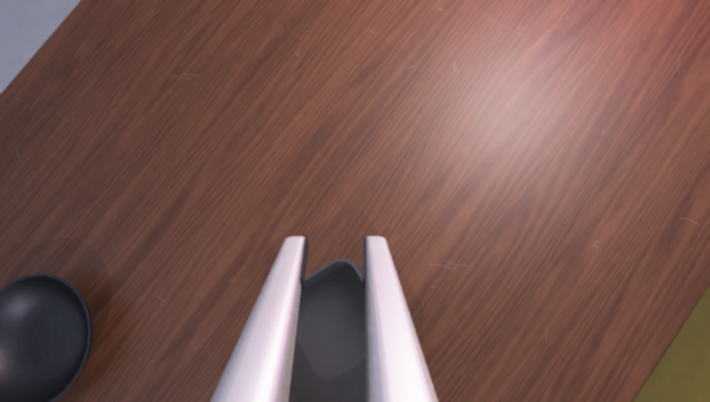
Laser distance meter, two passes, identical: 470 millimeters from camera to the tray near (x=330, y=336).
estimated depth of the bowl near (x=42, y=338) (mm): 517
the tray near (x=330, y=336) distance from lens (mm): 470
